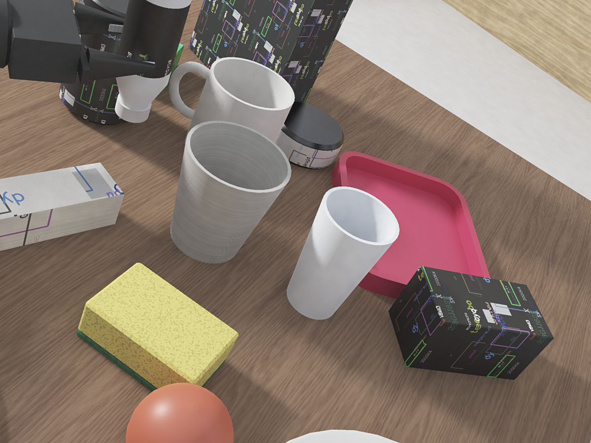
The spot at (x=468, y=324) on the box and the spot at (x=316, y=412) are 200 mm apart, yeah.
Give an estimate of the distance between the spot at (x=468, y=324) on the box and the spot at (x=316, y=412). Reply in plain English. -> Based on your figure, 200 mm.
